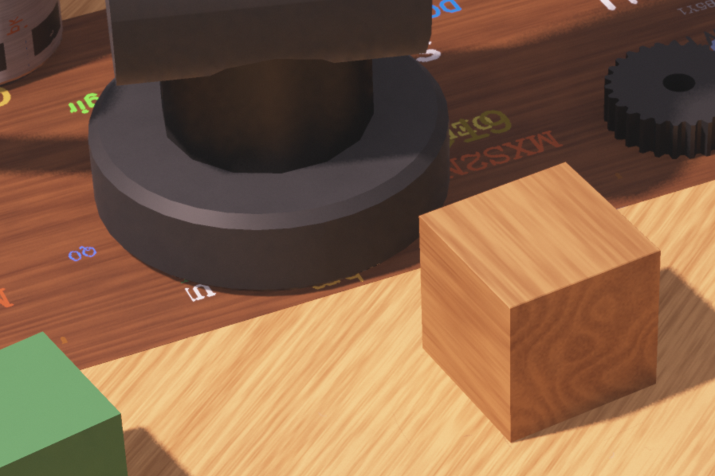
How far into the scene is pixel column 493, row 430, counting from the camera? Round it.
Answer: 102 centimeters
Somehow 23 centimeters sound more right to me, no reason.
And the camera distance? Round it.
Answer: 102 centimeters
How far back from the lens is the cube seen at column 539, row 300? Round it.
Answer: 98 centimeters
